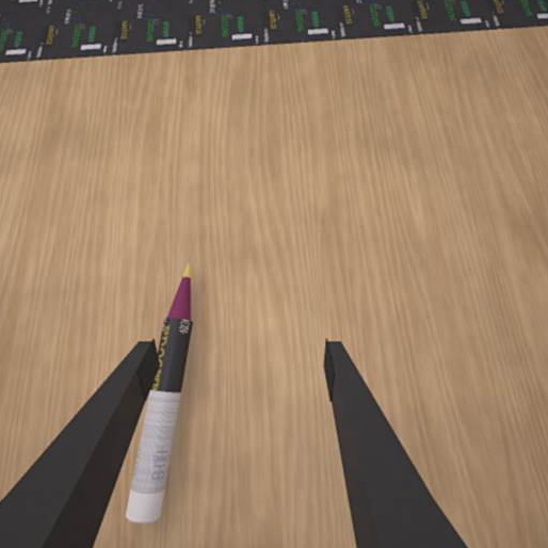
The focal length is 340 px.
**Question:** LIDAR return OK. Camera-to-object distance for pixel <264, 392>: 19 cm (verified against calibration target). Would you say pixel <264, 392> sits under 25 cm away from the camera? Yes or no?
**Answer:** Yes.

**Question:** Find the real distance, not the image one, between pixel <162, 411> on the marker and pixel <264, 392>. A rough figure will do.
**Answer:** 5 cm.

